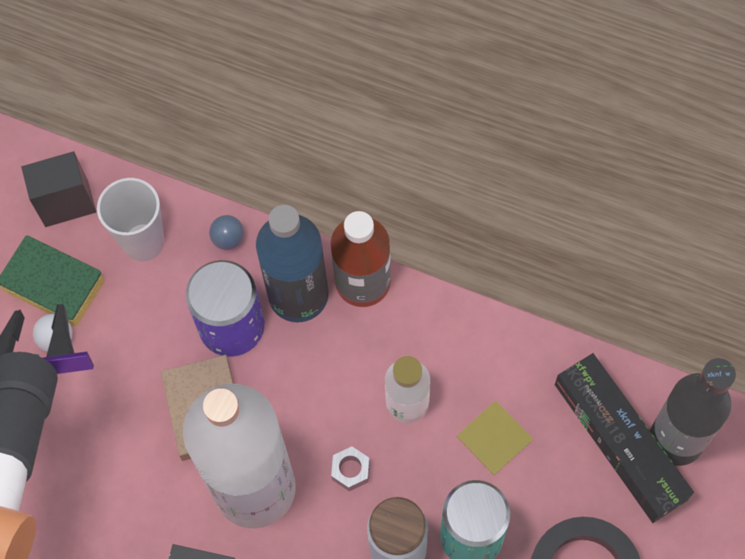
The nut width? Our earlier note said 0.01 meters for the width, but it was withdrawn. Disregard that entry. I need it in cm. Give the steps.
Depth ~ 155.7 cm
Opposite edges: (332, 467), (368, 470)
Span in the image = sqrt((368 - 332)**2 + (470 - 467)**2) = 36 px
Focal length ~ 1470 px
Actual span = depth * span in the image / focal length = 155.7 * 36 / 1470 = 3.8 cm
